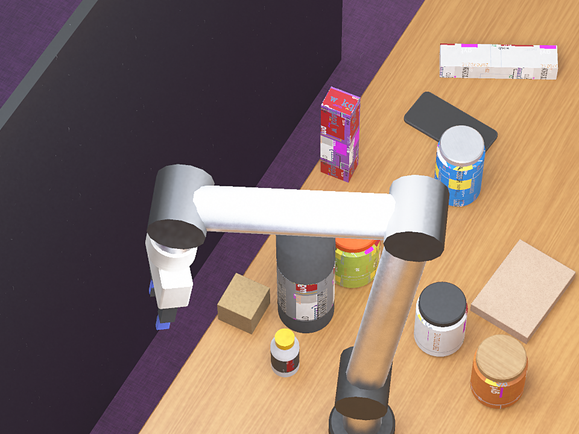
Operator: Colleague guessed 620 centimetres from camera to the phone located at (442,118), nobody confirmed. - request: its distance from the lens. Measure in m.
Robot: 3.67 m.
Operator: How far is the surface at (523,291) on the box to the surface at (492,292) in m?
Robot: 0.05 m.
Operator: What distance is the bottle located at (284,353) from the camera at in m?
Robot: 3.38 m.
